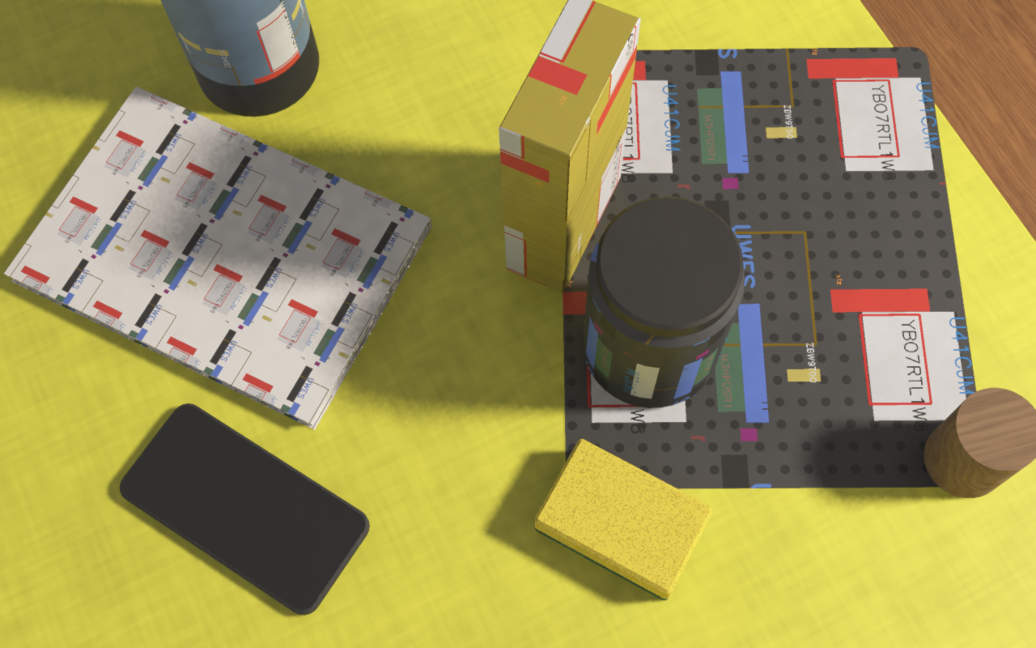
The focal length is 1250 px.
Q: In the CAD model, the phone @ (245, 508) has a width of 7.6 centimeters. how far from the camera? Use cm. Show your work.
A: Real size ≈ 7.6 cm, as given
Endpoints: (211, 557), (277, 458)
Size in pixels = √((277 − 211)² + (557 − 458)²) = 119 px
Distance from the camera = focal length × real size ÷ size in pixels = 1250 × 7.6 ÷ 119 = 79.8 cm
